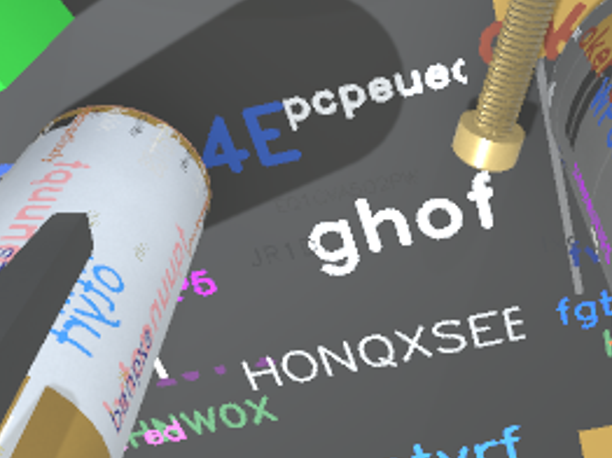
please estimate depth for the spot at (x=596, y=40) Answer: 18.7cm
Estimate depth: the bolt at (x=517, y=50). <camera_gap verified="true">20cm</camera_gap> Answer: 20cm
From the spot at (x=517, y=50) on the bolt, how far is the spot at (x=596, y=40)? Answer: 2.1cm
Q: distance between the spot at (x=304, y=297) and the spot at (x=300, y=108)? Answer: 7.1cm
